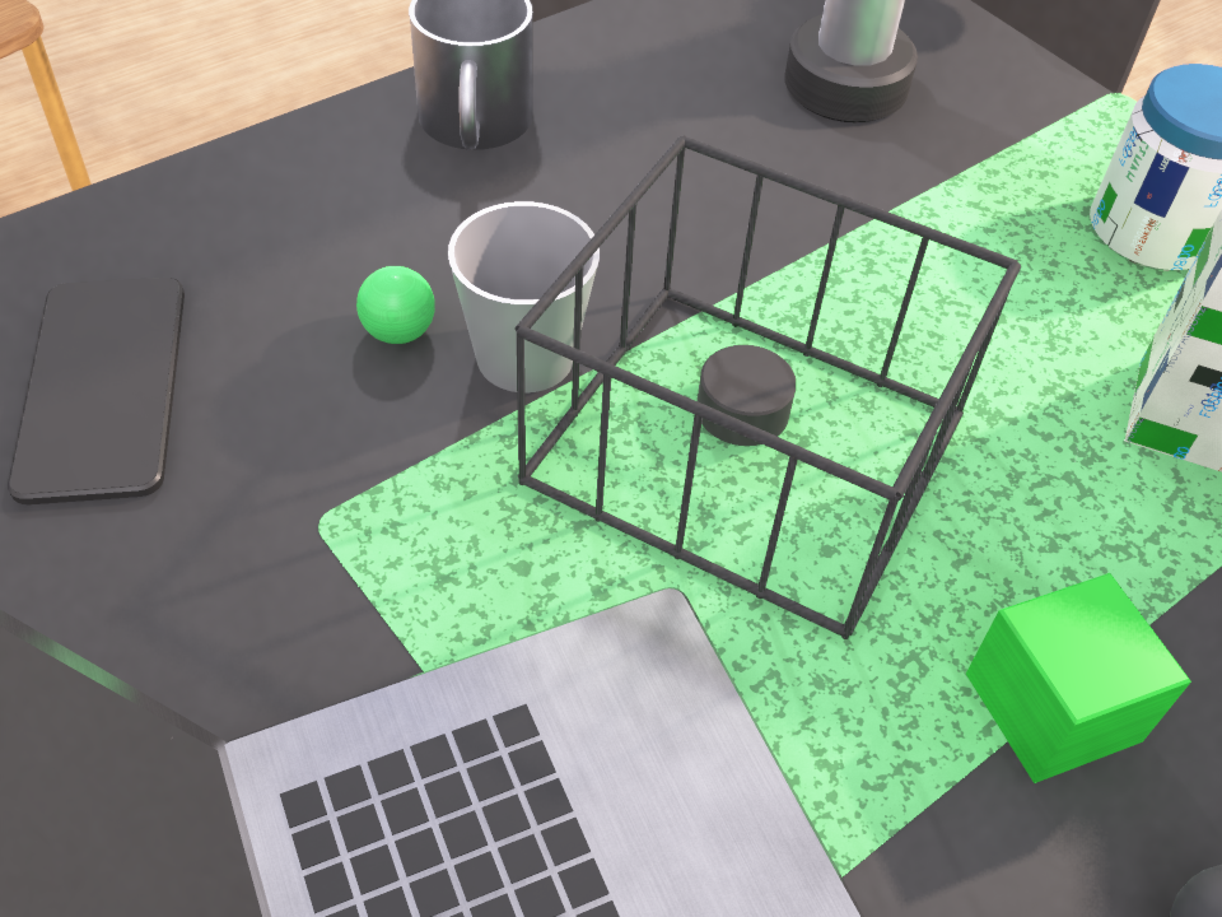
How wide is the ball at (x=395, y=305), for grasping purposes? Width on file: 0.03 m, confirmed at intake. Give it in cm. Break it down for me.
Actual size: about 3.0 cm (from the question)
Answer: 3.0 cm
